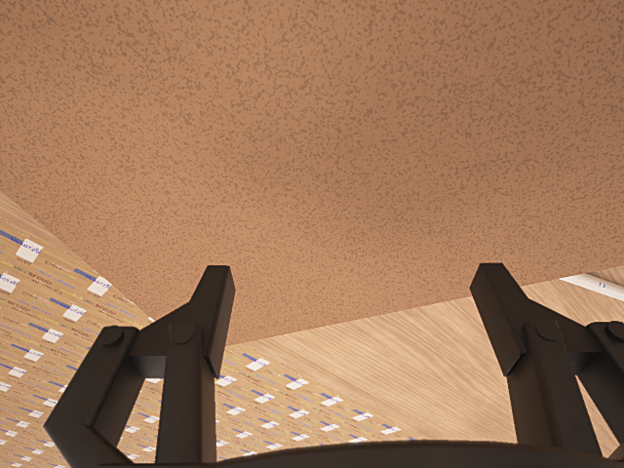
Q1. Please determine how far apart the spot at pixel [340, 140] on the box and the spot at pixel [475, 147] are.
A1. About 42 mm.

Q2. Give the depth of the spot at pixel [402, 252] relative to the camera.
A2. About 148 mm.

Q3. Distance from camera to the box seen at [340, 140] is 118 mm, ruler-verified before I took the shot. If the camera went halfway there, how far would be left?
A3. 59 mm.

